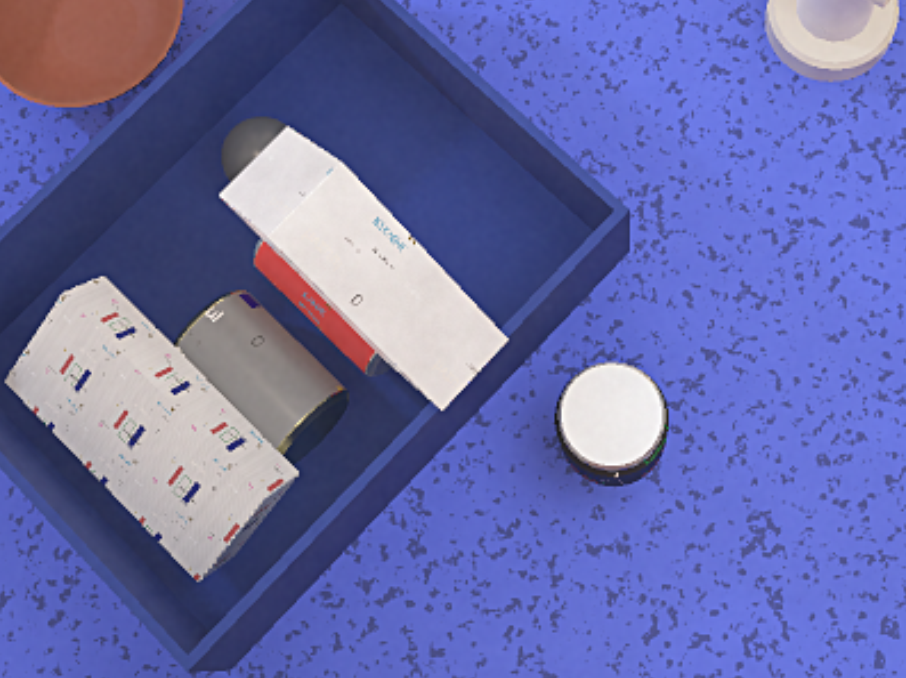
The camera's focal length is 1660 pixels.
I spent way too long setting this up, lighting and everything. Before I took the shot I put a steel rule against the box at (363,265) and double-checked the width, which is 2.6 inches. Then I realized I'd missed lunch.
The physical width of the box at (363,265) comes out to 2.6 inches.
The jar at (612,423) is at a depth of 43.6 inches.
